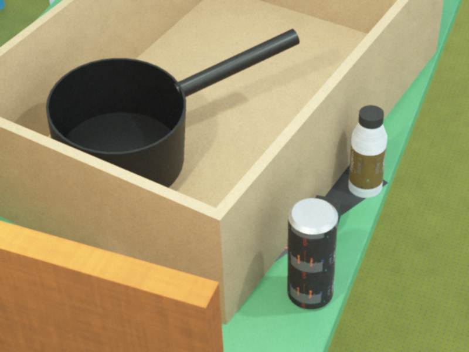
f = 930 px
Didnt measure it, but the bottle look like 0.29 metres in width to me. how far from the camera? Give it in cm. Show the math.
True size ≈ 4.3 cm
Endpoints: (350, 149), (385, 153)
Size in the image = sqrt((385 - 350)^2 + (153 - 149)^2) = 35 px
Depth = focal length * true size / size in the image = 930 * 4.3 / 35 = 114.3 cm
